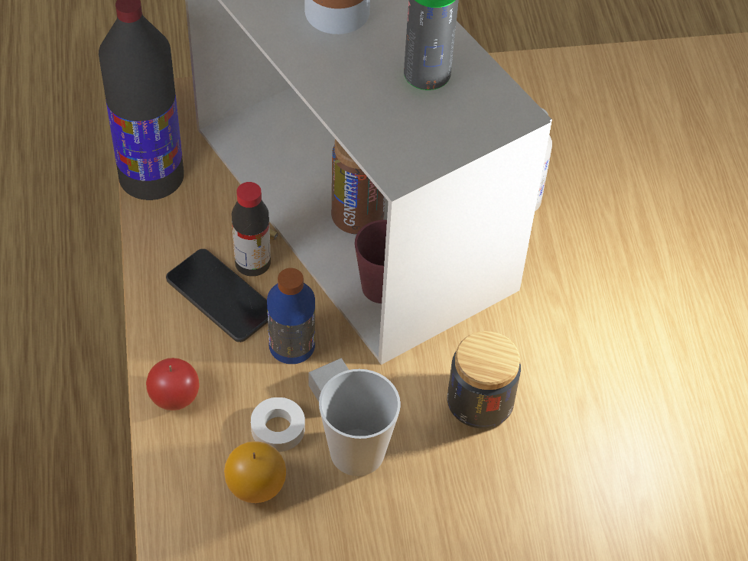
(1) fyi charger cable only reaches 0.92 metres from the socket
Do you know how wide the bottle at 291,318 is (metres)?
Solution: The bottle at 291,318 measures 0.06 metres across.
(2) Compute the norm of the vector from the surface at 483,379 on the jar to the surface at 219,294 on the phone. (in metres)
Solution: Between the surface at 483,379 on the jar and the surface at 219,294 on the phone, the distance is 0.38 metres.
